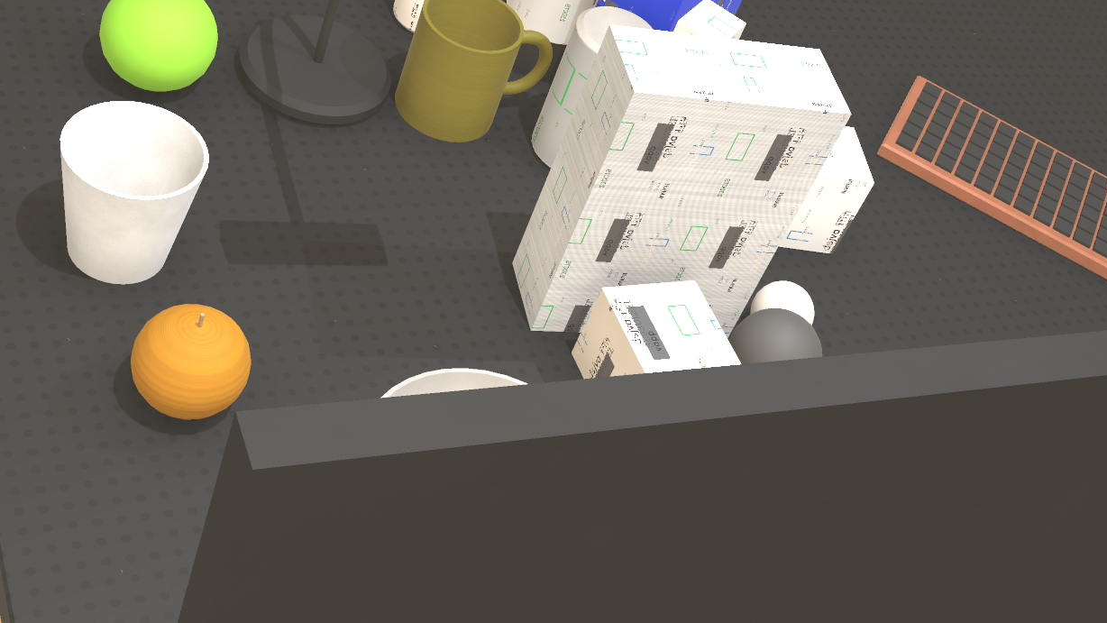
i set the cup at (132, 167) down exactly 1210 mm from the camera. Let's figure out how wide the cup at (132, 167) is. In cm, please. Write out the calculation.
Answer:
Distance from the camera = 121.0 cm, as given
Edges: (63, 192), (196, 192)
Apparent size = 196 - 63 = 133 px
Focal length ≈ 1680 px
True size = distance from the camera × apparent size / focal length = 121.0 × 133 / 1680 = 9.6 cm
